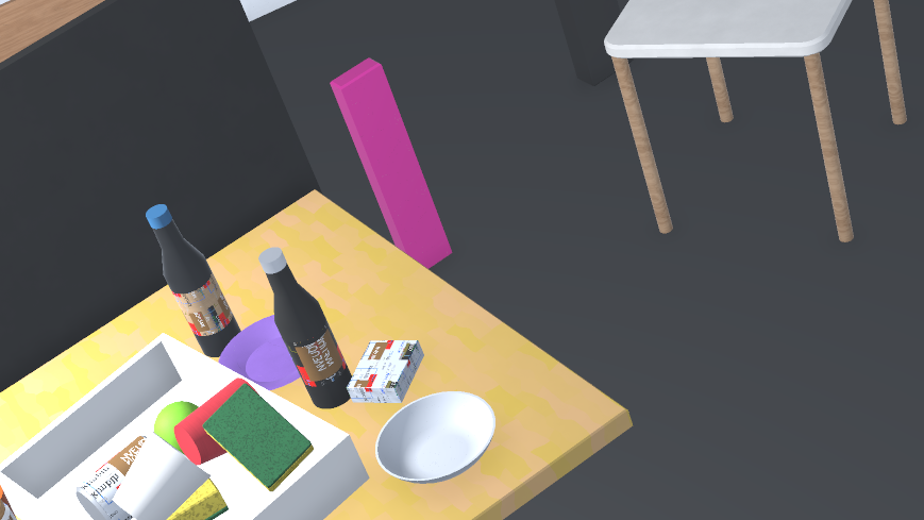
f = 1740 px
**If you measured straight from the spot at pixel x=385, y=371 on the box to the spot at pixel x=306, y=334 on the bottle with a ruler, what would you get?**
My estimate is 0.12 meters.

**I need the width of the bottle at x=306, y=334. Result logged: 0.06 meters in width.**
It's 0.06 meters, as stated.

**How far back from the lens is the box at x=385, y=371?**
It's 2.23 meters away.

